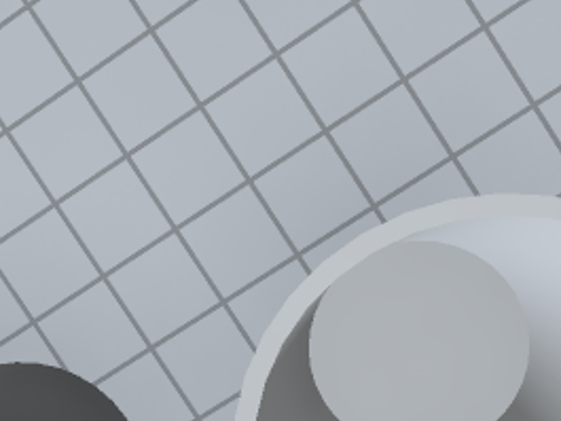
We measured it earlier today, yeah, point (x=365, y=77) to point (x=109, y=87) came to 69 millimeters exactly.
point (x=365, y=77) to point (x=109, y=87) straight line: 69 millimeters
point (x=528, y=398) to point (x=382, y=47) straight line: 100 millimeters
